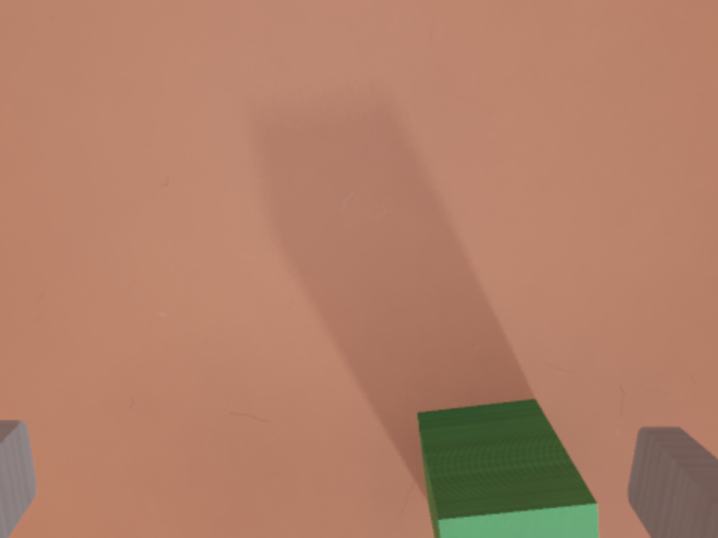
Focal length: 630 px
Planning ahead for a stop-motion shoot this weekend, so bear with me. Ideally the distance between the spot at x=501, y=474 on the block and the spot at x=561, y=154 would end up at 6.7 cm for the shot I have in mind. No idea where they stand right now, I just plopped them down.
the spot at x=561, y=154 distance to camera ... 14.4 cm
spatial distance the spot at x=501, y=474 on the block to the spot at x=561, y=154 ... 7.2 cm
